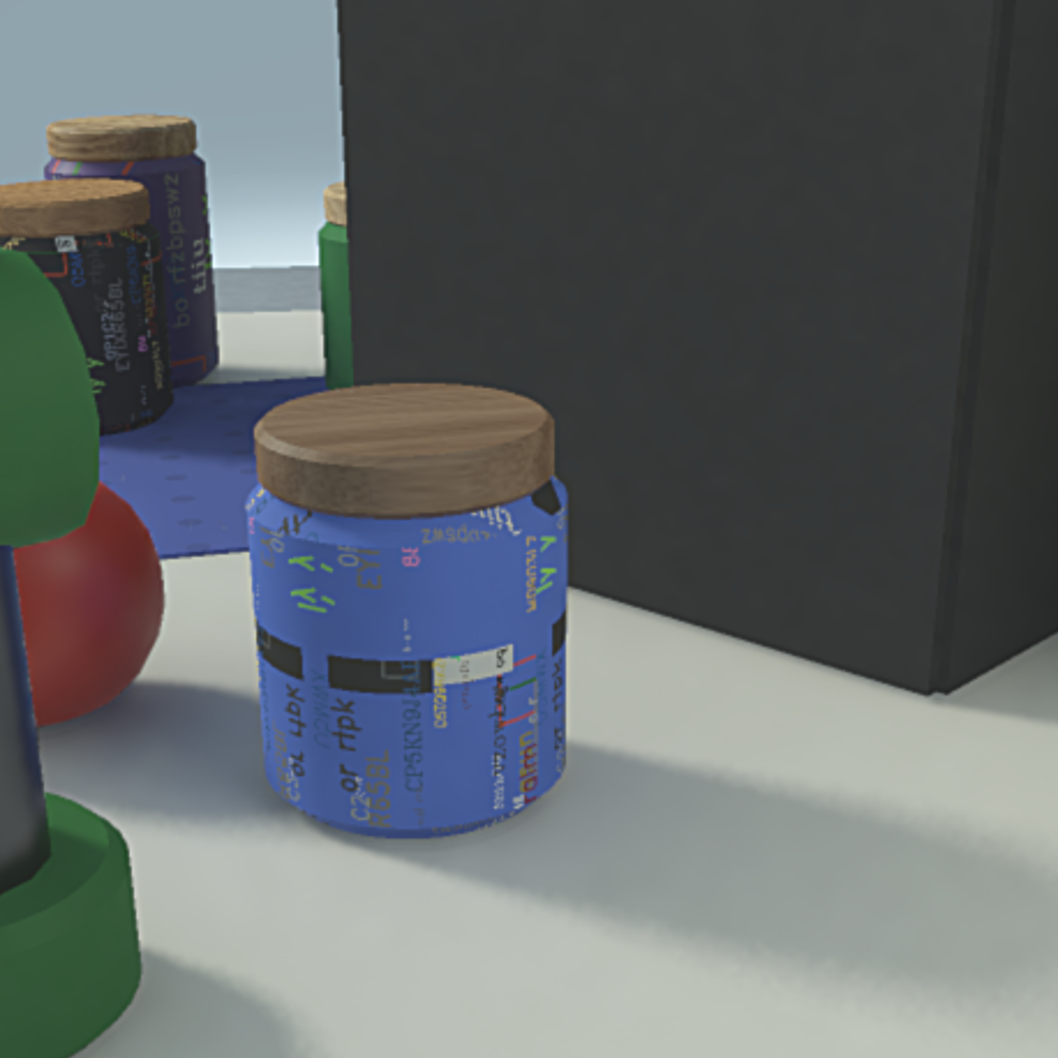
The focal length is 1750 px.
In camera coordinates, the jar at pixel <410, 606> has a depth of 40.4 centimeters.
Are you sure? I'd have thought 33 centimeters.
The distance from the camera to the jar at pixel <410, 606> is 40.4 centimeters.
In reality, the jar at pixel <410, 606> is 7.5 centimeters wide.
